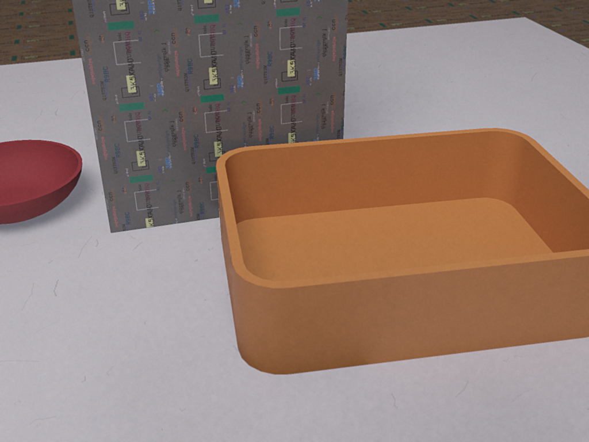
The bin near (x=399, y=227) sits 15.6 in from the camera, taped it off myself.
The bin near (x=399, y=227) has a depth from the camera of 15.6 in.
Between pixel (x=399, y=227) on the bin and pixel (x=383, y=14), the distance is 114.1 in.
